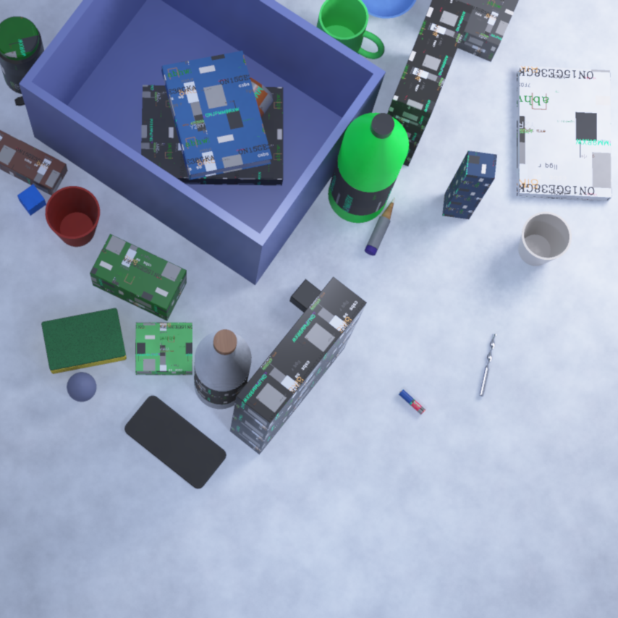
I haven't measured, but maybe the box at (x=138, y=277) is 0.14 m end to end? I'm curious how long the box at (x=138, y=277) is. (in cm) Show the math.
Depth ≈ 221.3 cm
Edges: (97, 257), (178, 296)
Apparent span = √((178 - 97)² + (296 - 257)²) = 90 px
Focal length ≈ 1560 px
True span = depth × apparent span / focal length = 221.3 × 90 / 1560 = 12.8 cm
